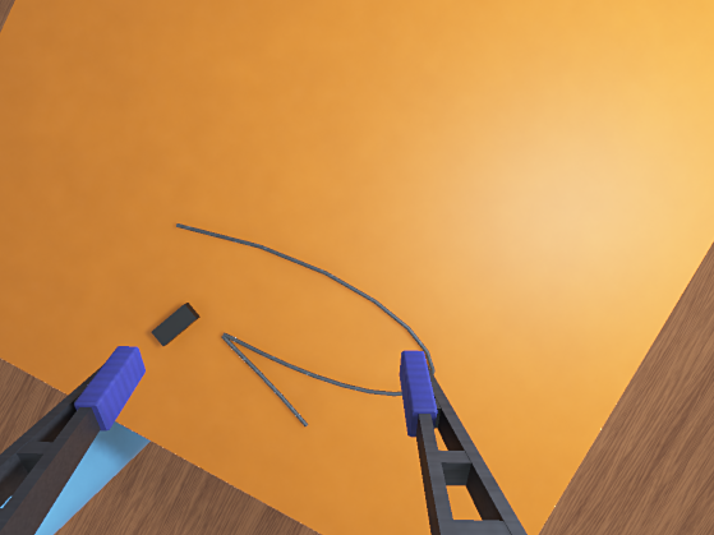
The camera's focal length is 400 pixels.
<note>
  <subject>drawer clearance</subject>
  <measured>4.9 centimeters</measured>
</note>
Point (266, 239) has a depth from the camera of 38.8 centimeters.
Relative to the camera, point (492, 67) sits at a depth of 37.7 centimeters.
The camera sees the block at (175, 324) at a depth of 38.3 centimeters.
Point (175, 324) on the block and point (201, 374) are 5.6 centimeters apart.
